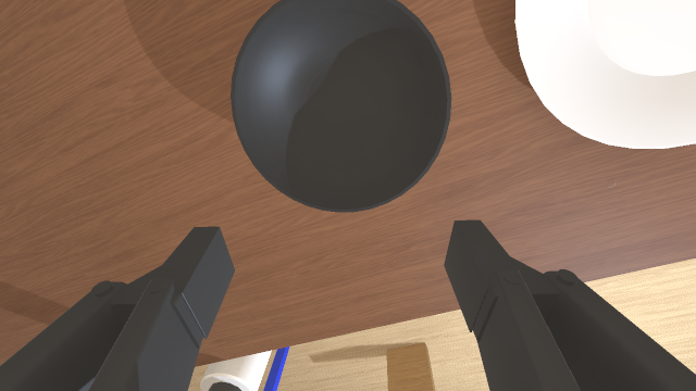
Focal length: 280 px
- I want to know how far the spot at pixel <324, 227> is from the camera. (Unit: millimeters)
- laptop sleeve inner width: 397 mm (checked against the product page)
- 321 mm
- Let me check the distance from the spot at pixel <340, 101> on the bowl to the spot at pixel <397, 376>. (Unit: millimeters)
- 1668 mm
